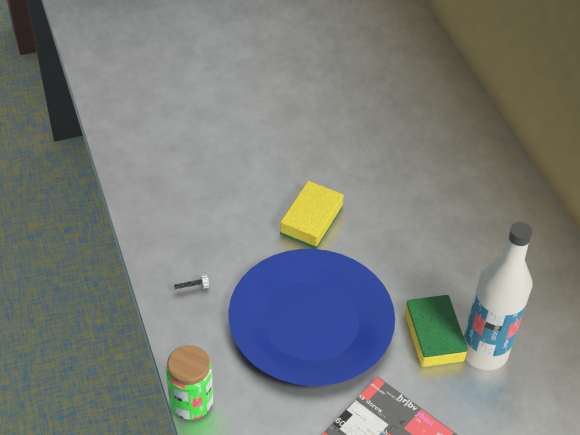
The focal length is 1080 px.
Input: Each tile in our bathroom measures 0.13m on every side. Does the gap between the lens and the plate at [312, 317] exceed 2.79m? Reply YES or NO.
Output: NO
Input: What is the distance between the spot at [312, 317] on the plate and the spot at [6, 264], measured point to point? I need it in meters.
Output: They're about 1.31m apart.
